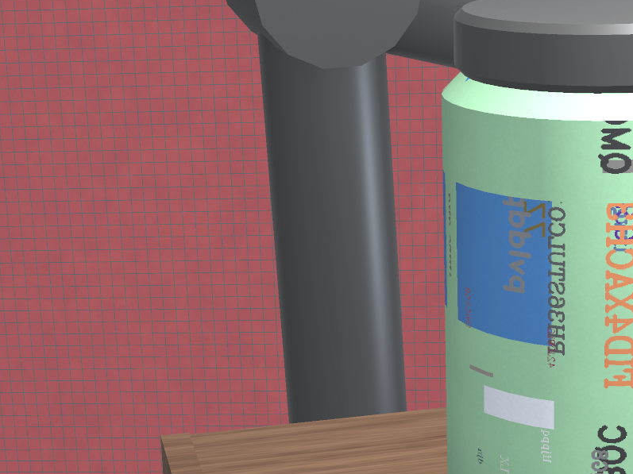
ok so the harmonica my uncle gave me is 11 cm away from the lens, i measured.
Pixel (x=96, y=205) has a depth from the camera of 384.5 cm.
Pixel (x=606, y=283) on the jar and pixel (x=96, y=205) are 353 cm apart.
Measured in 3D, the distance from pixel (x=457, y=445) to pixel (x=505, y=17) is 10.5 cm.
